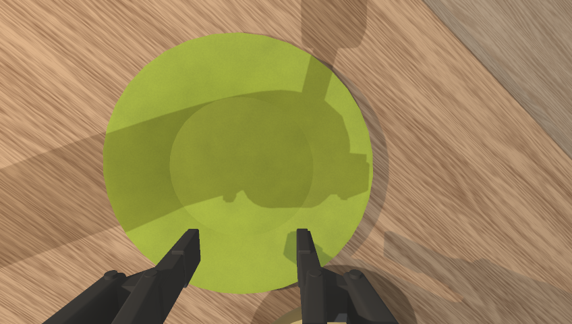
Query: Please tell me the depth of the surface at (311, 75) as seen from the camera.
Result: 0.21 meters
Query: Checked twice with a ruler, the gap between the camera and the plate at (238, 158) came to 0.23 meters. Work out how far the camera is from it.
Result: 0.23 meters
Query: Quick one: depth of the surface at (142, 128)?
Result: 0.22 meters
